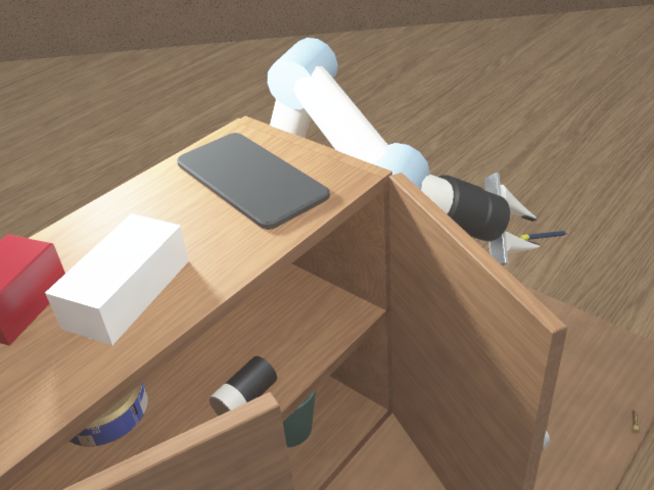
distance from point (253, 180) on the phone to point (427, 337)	236 millimetres
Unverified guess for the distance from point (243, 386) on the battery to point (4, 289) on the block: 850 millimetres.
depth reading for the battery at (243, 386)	664 millimetres
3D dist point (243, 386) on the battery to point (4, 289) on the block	240 millimetres
